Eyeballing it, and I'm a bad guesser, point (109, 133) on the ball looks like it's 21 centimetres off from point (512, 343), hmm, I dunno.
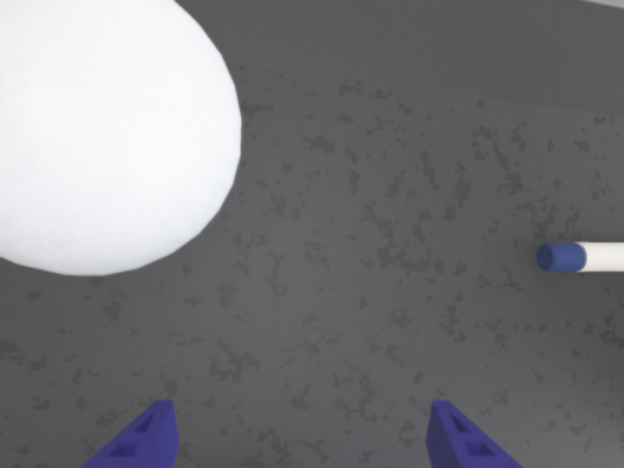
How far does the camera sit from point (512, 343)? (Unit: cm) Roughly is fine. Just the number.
16
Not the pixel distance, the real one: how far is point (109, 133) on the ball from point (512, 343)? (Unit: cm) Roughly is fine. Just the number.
16
